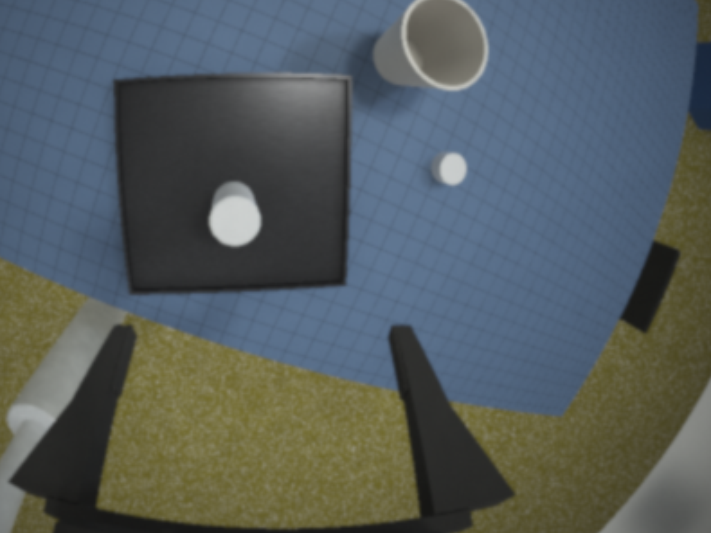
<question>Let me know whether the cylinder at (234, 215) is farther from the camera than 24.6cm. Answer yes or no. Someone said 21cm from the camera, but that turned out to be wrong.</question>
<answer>Yes</answer>
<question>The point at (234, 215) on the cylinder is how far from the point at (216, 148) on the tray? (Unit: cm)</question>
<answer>10.2cm</answer>
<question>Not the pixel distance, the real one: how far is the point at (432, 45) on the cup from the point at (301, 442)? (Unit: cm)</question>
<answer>129.4cm</answer>
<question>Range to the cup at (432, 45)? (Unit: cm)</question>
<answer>35.7cm</answer>
